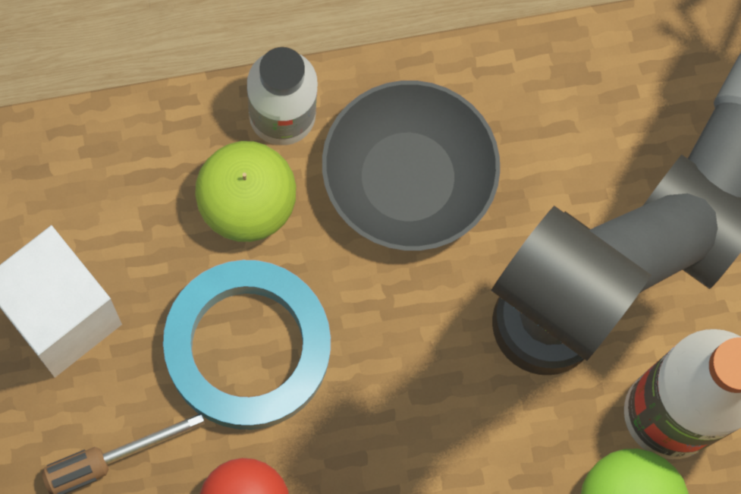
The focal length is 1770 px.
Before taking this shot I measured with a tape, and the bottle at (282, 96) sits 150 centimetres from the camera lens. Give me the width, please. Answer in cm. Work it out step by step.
Depth ≈ 150.0 cm (from the question)
Endpoints: (248, 96), (316, 96)
Size in the image = 316 - 248 = 68 px
True size = depth × size in the image / focal length = 150.0 × 68 / 1770 = 5.8 cm
